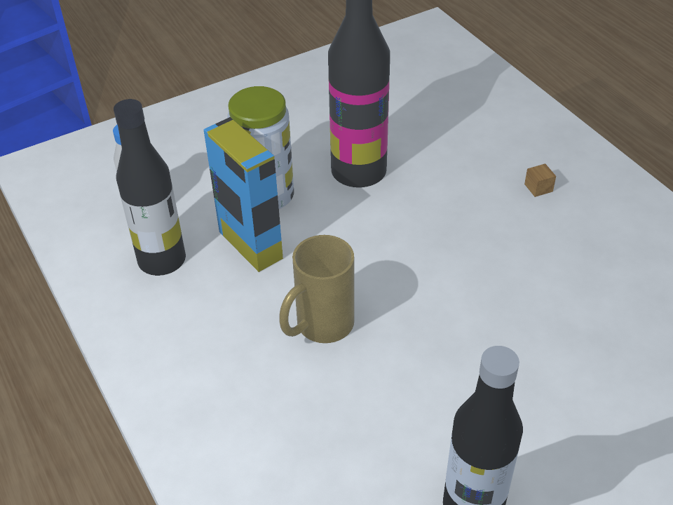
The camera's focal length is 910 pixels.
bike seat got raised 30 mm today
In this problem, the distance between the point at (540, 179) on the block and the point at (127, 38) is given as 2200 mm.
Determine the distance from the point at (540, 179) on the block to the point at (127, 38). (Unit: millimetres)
2200 mm
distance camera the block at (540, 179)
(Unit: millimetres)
Around 1349 mm
